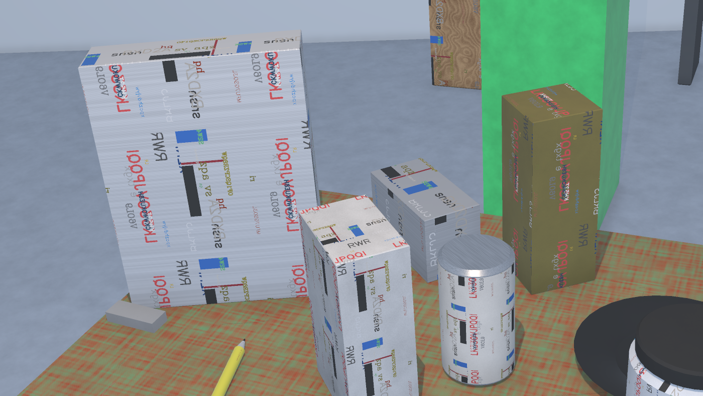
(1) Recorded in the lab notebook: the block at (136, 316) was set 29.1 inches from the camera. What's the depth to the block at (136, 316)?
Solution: 29.1 inches
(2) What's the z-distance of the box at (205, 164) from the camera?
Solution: About 27.7 inches
